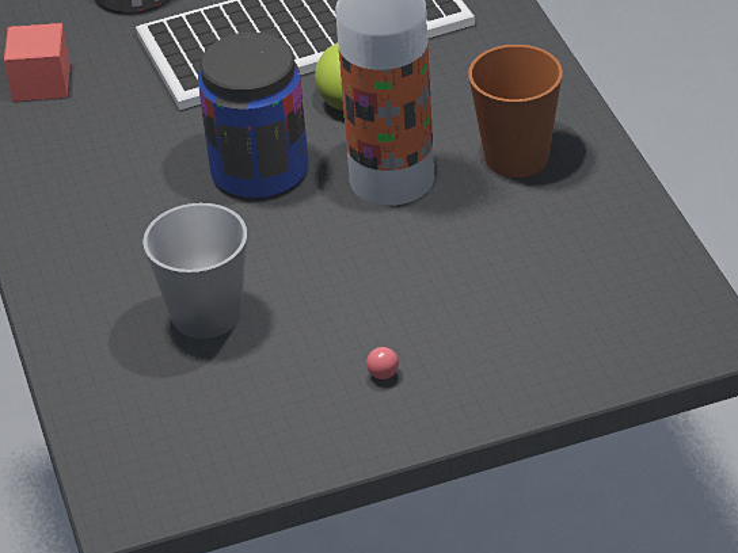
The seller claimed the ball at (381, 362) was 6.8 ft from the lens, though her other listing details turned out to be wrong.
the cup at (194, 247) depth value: 6 ft
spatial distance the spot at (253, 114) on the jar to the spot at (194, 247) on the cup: 0.4 ft
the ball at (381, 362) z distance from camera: 5.7 ft
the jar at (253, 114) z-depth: 6.1 ft
